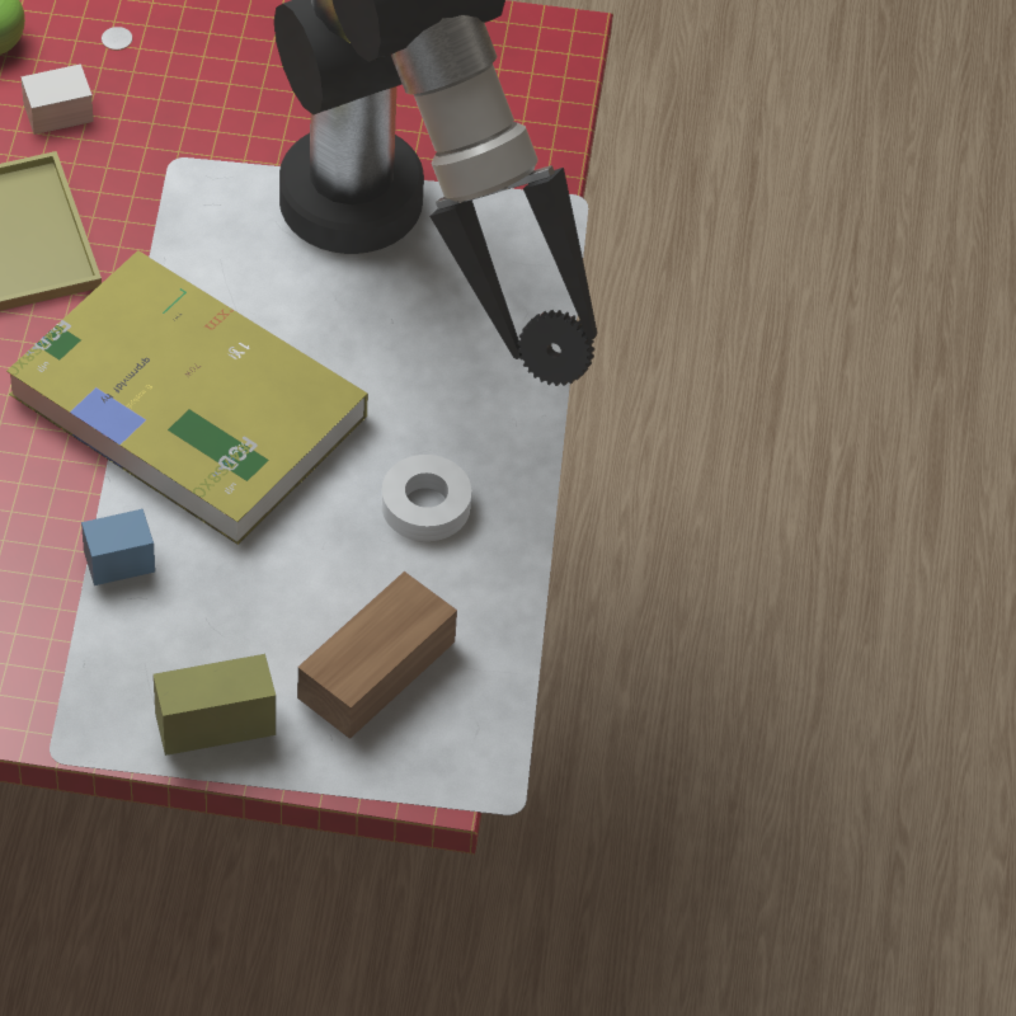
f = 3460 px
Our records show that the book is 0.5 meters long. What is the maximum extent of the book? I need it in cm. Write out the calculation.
Real span = 50.0 cm, as given
No estimate is needed, so the answer is 50.0 cm.
